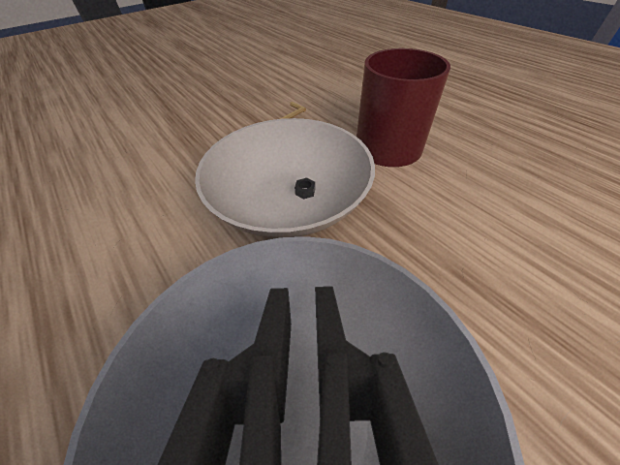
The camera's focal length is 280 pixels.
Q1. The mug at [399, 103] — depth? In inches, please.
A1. 8.8 inches

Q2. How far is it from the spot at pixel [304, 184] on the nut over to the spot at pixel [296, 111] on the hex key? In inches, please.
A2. 5.3 inches

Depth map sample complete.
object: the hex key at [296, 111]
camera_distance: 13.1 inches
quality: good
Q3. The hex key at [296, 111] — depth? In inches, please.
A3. 13.1 inches

